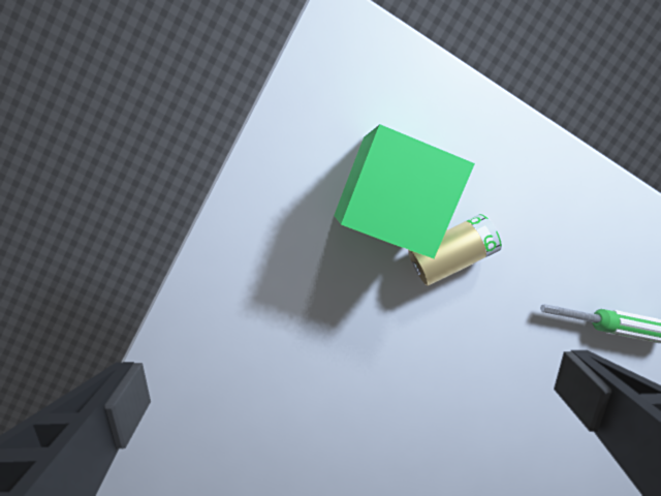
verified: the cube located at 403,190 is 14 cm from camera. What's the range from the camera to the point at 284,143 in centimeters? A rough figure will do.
The camera is 17 cm from the point at 284,143.
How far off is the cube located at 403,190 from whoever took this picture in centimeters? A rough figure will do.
14 cm from the camera.
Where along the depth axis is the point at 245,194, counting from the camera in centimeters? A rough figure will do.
It's 18 cm away.
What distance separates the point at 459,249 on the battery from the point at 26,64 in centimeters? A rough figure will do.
I get 98 cm.
